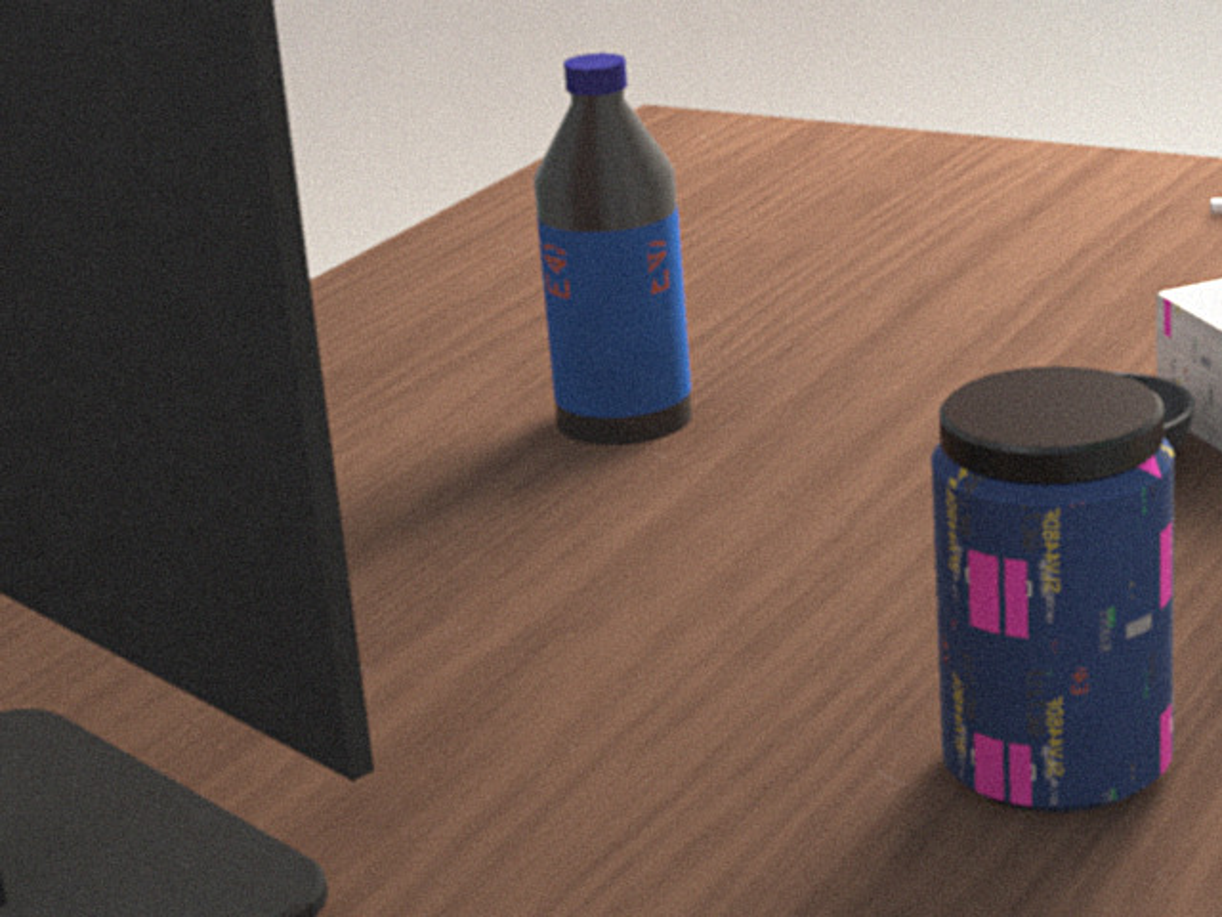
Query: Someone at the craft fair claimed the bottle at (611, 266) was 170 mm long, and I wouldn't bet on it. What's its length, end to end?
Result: 192 mm
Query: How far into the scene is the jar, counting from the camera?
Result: 957 mm
